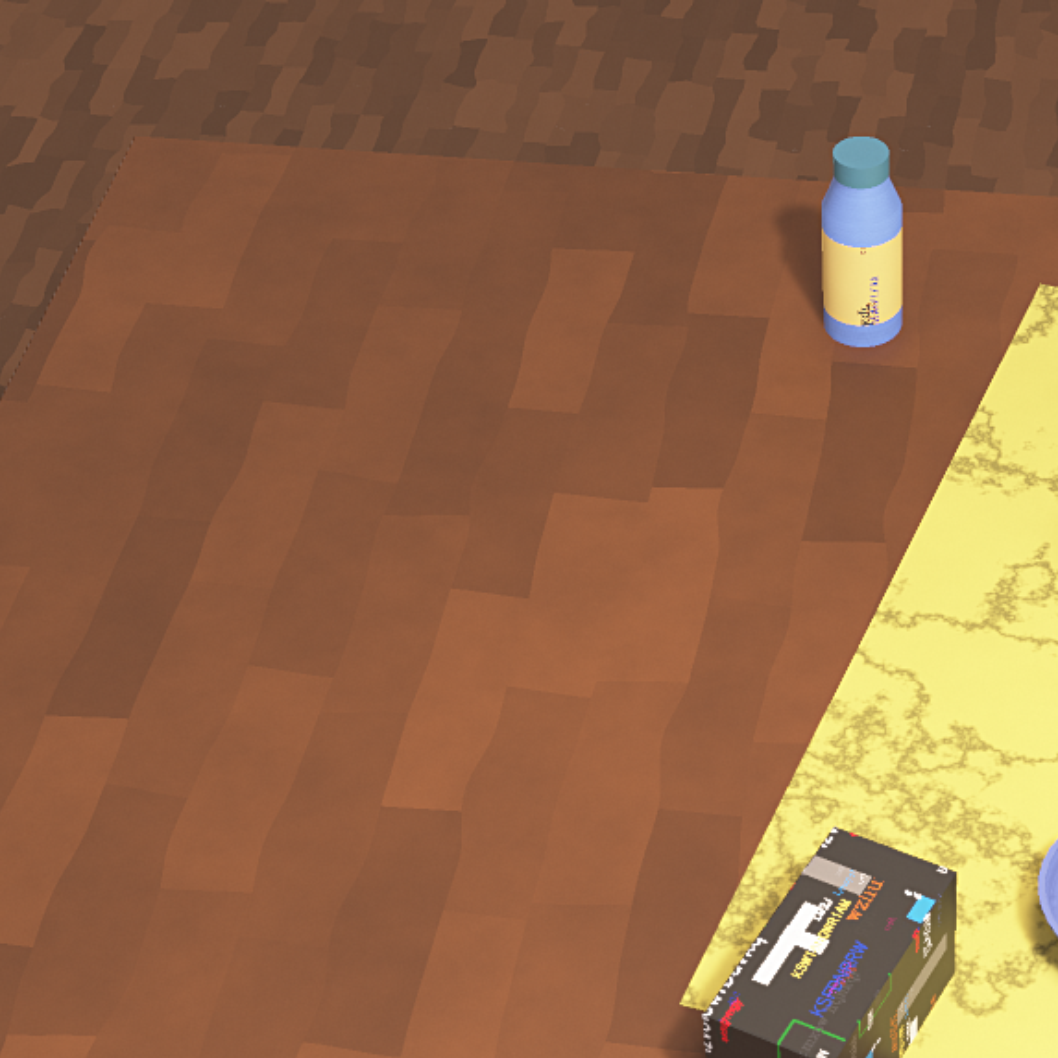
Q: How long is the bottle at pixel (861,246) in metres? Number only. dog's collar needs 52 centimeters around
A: 0.12
